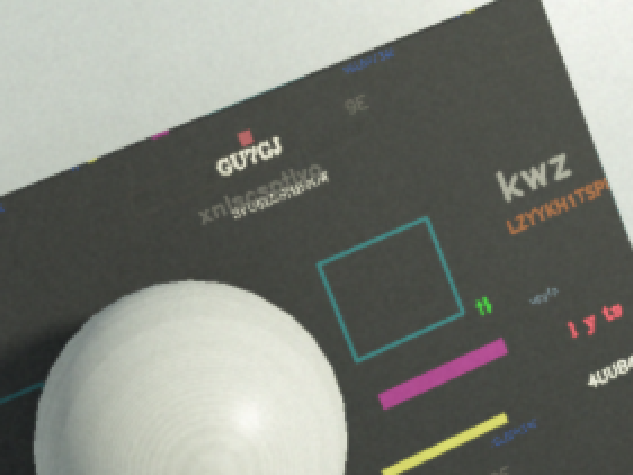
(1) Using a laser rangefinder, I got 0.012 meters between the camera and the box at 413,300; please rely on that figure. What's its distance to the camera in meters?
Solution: About 0.232 meters, going by the photo. Is 0.012 meters a typo?
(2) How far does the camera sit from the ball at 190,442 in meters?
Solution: 0.165 meters
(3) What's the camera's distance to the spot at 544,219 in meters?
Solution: 0.238 meters
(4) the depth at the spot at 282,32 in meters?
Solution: 0.257 meters
